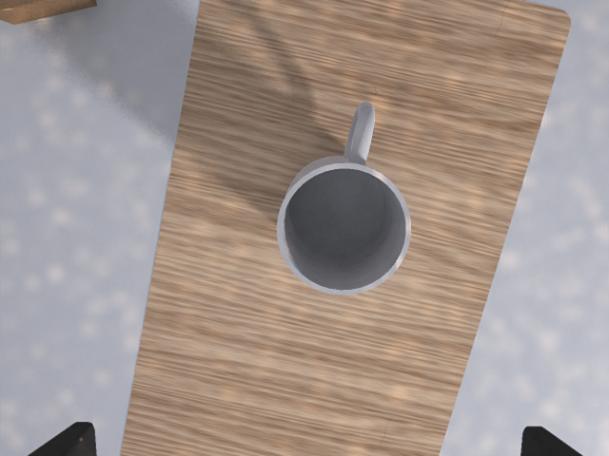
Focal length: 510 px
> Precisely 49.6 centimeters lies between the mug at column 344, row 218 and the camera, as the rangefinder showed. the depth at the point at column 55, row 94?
approximately 48.4 centimeters
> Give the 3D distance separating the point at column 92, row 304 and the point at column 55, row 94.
approximately 21.2 centimeters
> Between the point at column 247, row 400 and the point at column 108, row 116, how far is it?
approximately 32.3 centimeters
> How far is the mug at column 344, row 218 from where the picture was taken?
49.6 centimeters
